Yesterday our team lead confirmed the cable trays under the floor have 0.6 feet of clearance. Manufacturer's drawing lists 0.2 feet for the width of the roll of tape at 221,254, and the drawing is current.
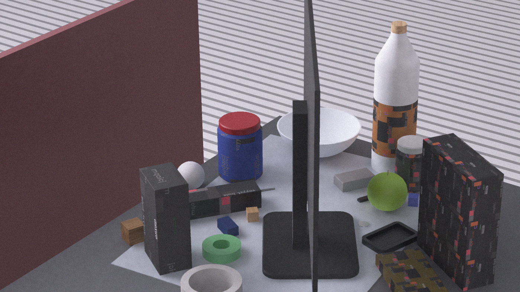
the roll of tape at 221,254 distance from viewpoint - 5.9 feet
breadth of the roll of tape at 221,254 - 0.2 feet
